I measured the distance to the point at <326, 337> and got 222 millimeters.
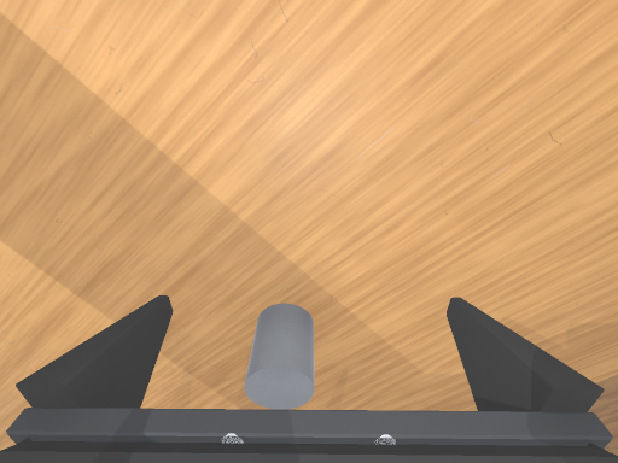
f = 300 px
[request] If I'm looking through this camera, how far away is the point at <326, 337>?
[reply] 222 millimeters.
